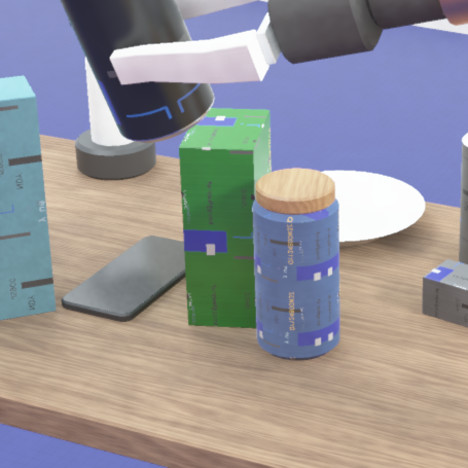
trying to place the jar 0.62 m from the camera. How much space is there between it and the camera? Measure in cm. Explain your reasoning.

Physical size ≈ 7.1 cm
Edge pixels: (254, 265), (339, 264)
Size in pixels = √((339 - 254)² + (265 - 264)²) = 85 px
Focal length ≈ 1540 px
Distance = focal length × physical size / size in pixels = 1540 × 7.1 / 85 = 128.6 cm
